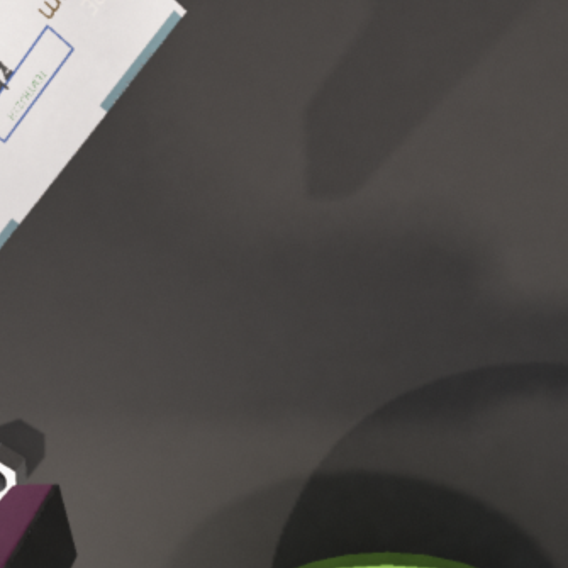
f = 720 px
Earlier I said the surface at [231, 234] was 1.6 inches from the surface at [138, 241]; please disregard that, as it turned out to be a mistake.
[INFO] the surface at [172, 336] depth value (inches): 7.2
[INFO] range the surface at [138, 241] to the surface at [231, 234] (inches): 0.9
